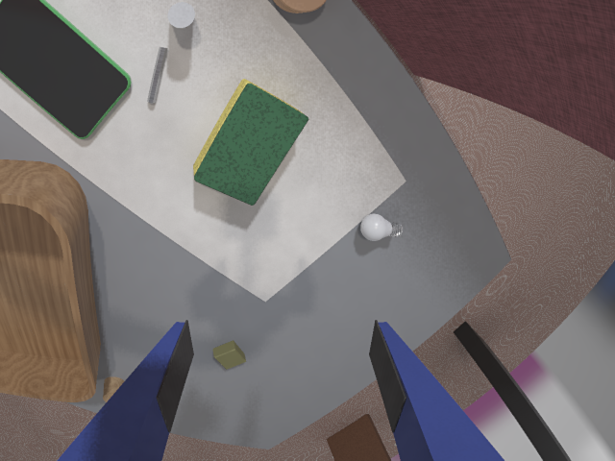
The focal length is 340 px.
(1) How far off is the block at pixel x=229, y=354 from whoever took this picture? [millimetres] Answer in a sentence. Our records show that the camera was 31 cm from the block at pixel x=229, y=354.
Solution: The answer is 310 mm.
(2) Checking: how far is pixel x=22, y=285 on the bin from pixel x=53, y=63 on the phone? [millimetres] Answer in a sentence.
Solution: It comes to 180 mm.
